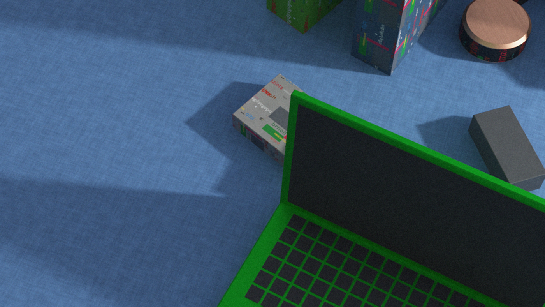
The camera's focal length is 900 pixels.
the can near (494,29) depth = 1102 millimeters
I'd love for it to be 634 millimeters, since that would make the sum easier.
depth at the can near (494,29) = 1102 millimeters
